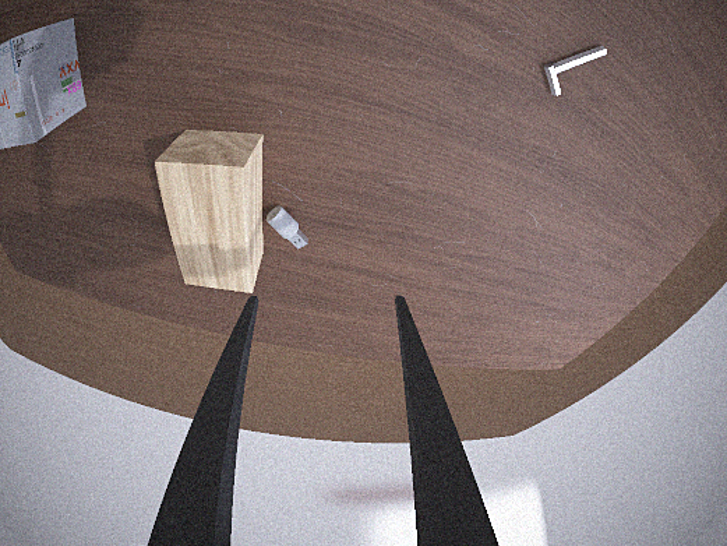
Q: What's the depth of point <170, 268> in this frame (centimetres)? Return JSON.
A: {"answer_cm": 23}
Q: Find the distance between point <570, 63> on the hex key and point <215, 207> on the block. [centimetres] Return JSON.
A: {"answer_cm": 20}
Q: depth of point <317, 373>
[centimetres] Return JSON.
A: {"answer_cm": 239.7}
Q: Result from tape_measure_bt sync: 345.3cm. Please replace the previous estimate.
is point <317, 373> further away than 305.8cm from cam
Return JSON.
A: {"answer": true}
